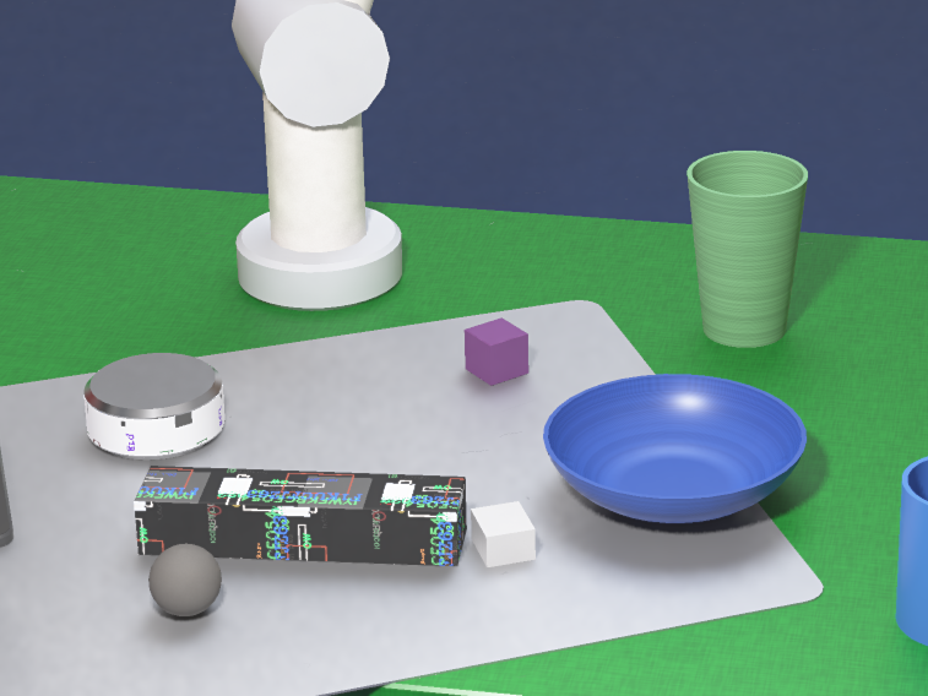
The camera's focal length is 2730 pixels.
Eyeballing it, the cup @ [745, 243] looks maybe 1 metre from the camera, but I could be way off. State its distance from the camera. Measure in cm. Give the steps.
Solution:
Physical size ≈ 13.3 cm
Edges: (747, 151), (747, 347)
Apparent size = 347 - 151 = 196 px
Distance = focal length × physical size / apparent size = 2730 × 13.3 / 196 = 185.2 cm
